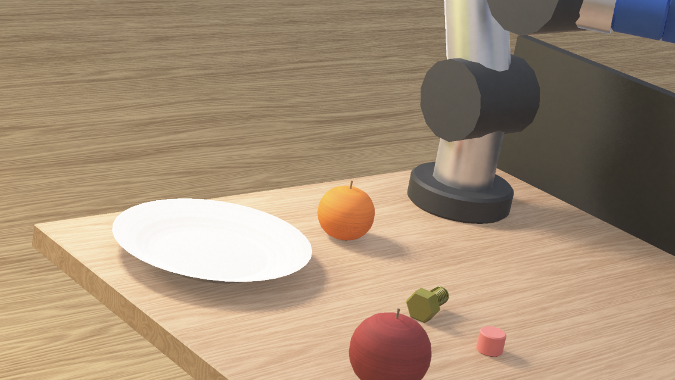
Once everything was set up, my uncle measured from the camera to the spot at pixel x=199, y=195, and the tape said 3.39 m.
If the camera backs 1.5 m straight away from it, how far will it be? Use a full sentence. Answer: That comes to 4.89 m.
